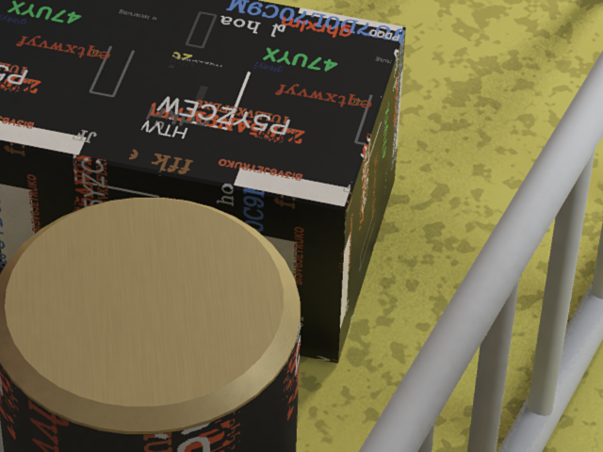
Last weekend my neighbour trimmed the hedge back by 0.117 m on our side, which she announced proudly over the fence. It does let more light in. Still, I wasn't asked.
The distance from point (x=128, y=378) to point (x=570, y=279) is 0.137 m.
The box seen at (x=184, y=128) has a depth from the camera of 0.648 m.
